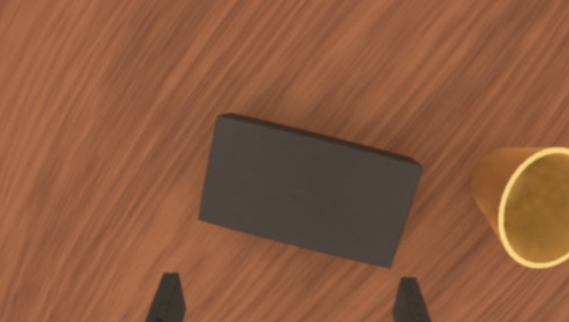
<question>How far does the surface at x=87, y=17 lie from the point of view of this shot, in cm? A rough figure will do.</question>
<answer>28</answer>
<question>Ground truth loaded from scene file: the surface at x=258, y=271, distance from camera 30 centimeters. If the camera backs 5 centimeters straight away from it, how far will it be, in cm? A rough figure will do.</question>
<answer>35</answer>
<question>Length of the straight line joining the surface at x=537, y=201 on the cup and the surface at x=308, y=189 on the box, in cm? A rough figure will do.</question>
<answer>17</answer>
